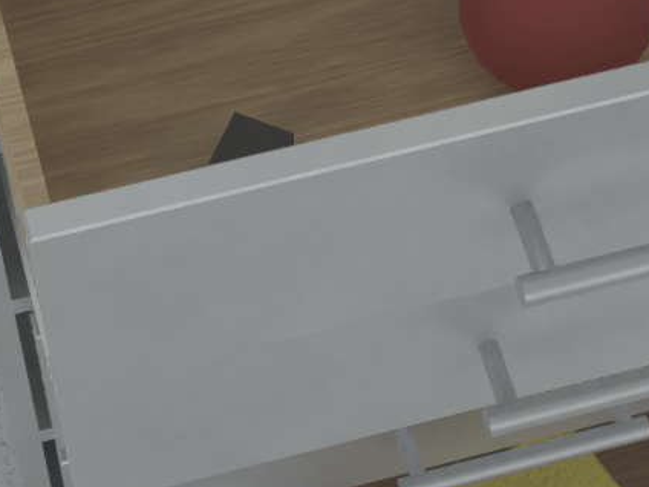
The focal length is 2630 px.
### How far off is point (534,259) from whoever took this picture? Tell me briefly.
It's roughly 85 centimeters from the lens.

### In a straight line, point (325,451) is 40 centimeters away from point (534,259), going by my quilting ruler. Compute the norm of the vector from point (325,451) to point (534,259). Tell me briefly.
The stated value is 40 centimeters.

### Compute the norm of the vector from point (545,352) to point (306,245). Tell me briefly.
Straight line: 18 centimeters.

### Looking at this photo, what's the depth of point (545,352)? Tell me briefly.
99 centimeters.

